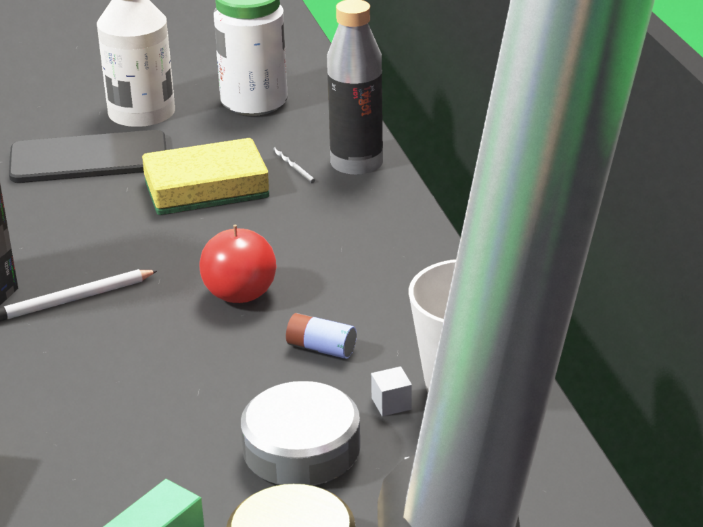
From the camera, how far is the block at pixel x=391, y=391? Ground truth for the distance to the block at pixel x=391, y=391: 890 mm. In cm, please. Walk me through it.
Distance from the camera = 89.0 cm (as stated)
So the depth is 89.0 cm.
